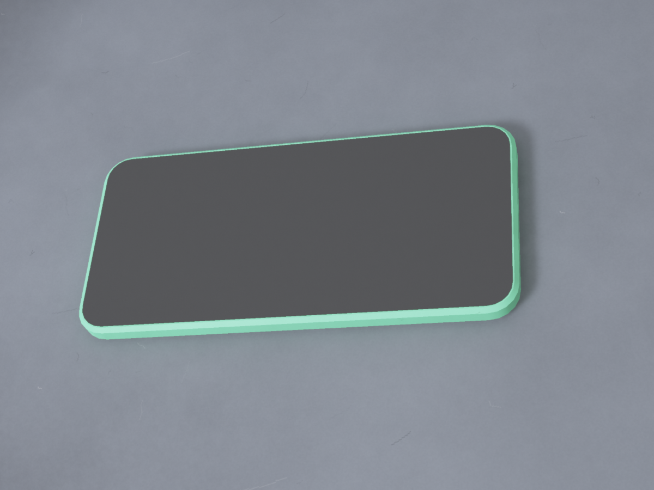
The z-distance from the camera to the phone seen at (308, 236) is 406 mm.
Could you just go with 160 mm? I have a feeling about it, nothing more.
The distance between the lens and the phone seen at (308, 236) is 406 mm.
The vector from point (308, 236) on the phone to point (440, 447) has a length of 92 mm.
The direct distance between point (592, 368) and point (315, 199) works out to 118 mm.
